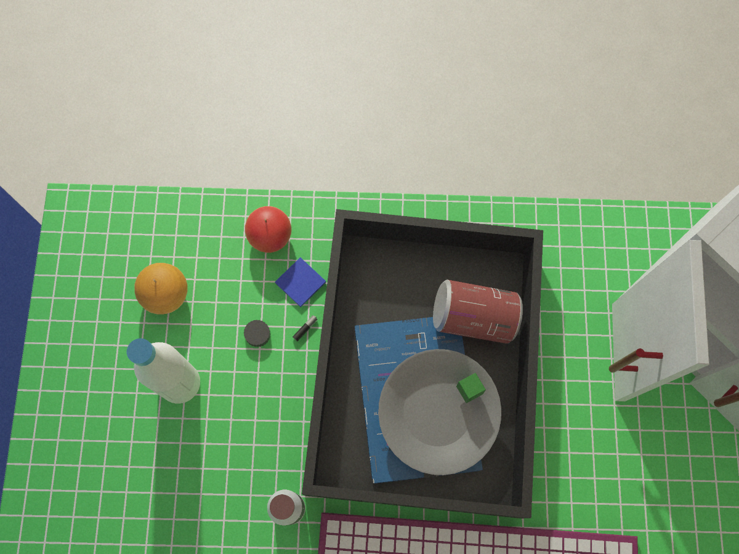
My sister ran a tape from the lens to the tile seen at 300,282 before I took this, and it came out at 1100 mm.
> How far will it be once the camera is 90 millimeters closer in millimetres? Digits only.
1010
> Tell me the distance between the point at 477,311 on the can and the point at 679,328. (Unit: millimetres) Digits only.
244
